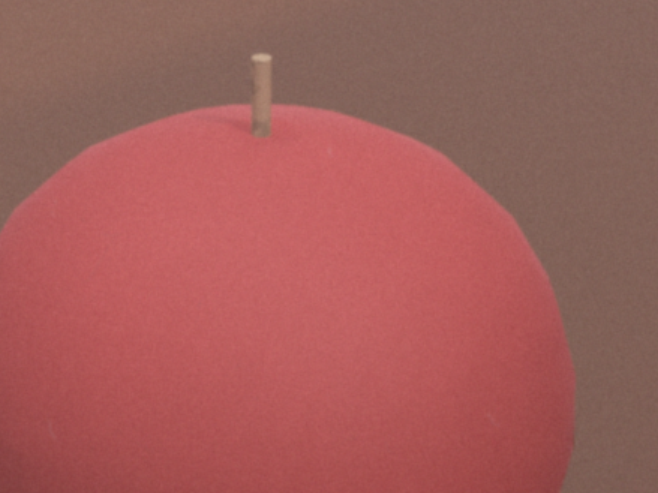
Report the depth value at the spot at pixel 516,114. 1.187 meters
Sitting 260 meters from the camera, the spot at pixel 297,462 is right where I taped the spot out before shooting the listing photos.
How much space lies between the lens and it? About 0.948 meters, going by the photo. Is 260 meters a typo?
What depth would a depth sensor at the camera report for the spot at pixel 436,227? 0.963 meters
